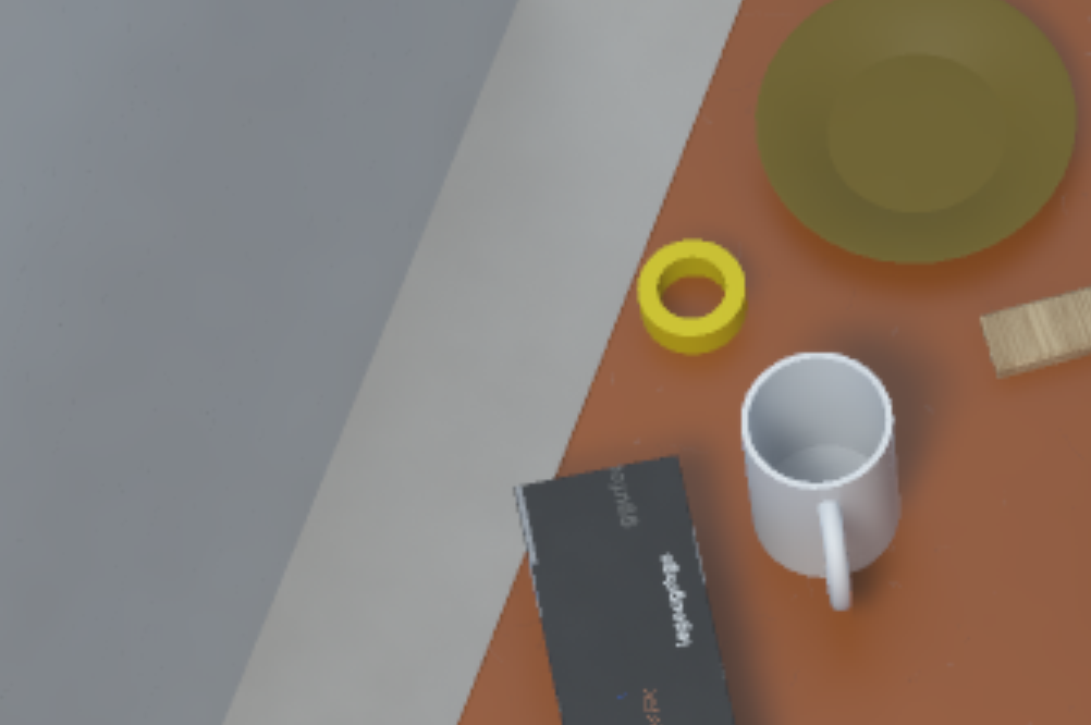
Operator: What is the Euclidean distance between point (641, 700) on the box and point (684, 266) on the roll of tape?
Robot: about 0.25 meters
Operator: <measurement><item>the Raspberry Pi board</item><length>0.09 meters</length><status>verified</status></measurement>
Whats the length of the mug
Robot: about 0.12 meters
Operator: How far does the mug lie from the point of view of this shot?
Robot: about 3.2 meters
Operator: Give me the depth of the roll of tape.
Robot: about 3.24 meters
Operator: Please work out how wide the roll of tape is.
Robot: about 0.05 meters
